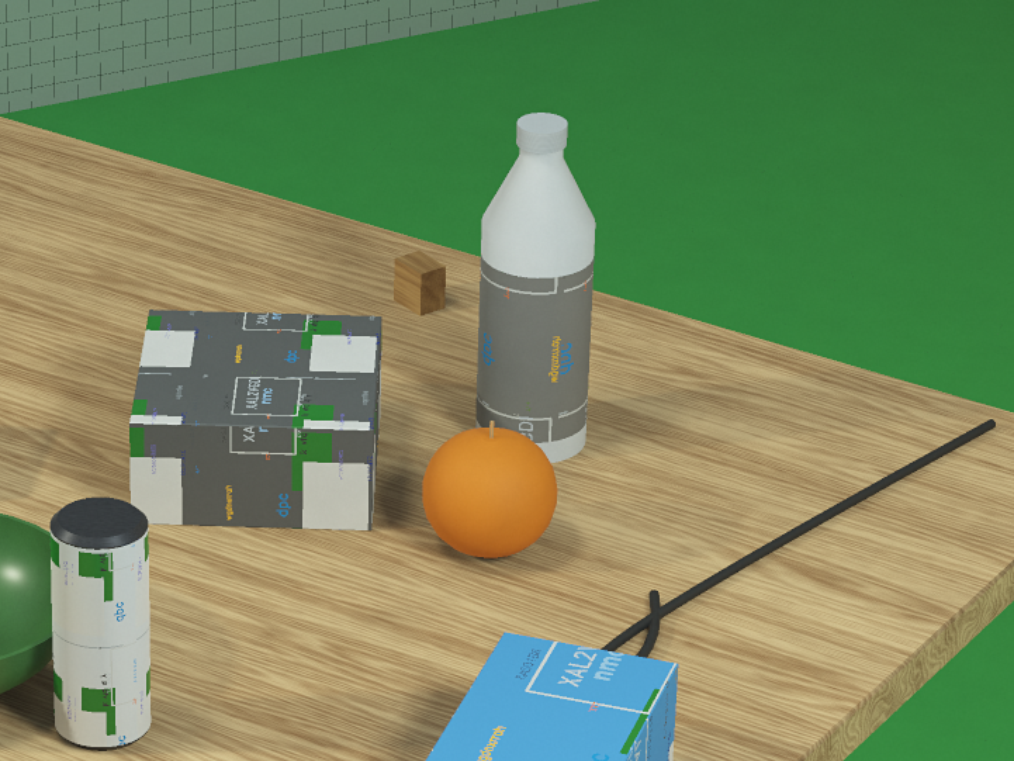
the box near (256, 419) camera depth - 2.68 metres
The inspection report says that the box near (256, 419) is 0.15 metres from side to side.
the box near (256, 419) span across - 0.15 metres
